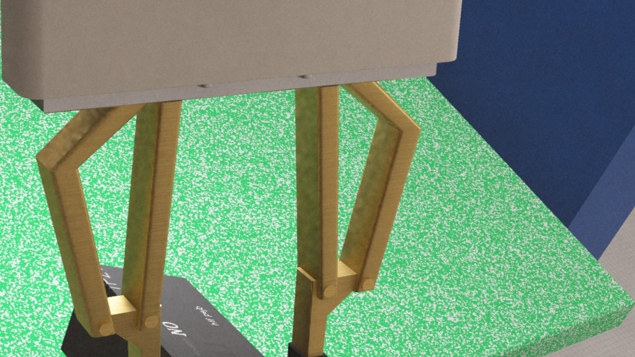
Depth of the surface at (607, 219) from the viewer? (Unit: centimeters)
approx. 152.7 cm
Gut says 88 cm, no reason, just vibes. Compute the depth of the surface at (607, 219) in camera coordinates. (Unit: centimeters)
approx. 152.7 cm
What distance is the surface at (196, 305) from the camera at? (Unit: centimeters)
approx. 55.8 cm
